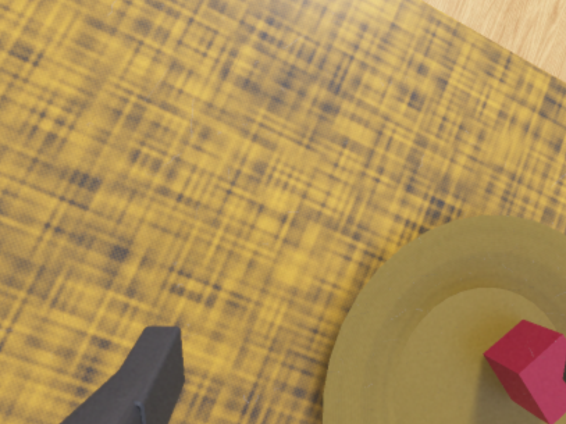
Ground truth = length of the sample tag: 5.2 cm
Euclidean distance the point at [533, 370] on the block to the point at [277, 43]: 23 cm
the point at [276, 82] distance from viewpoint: 26 cm
